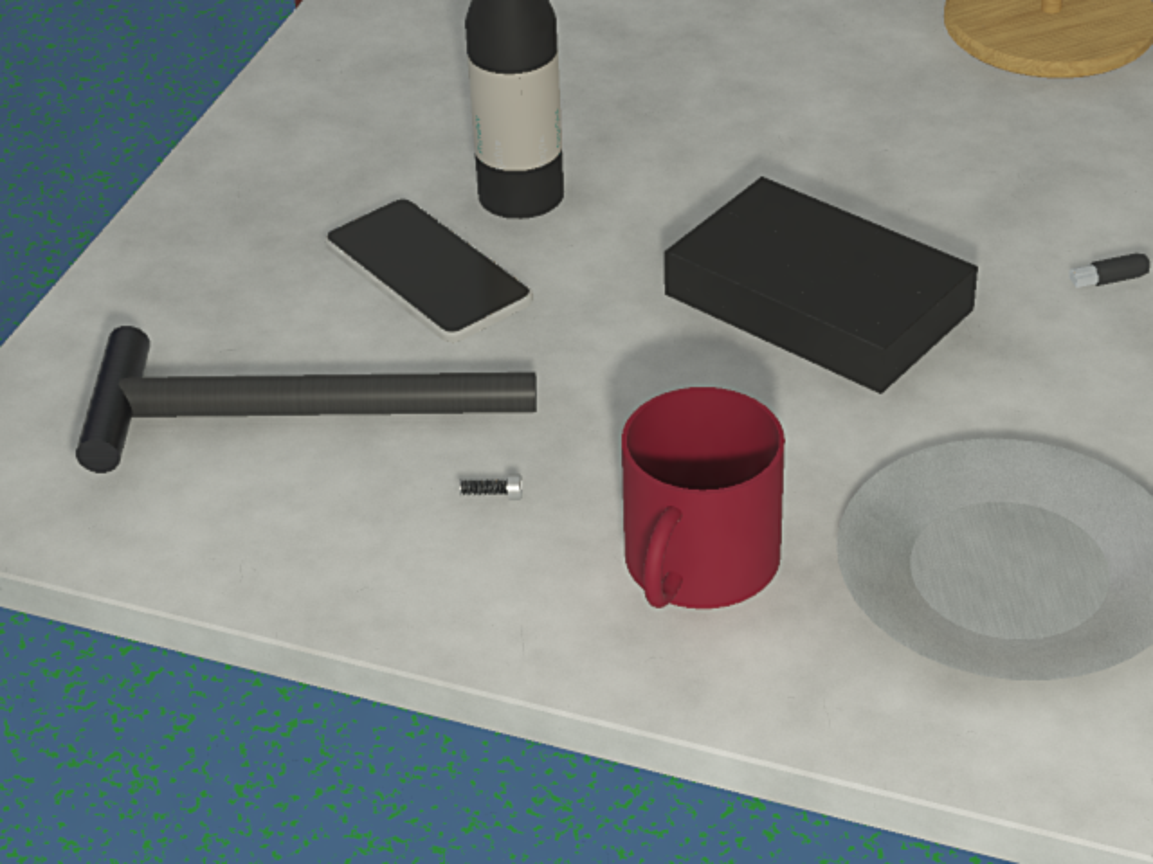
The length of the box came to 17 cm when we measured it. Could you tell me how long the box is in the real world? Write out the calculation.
Actual size = 17.0 cm (as stated)
So the length is 17.0 cm.
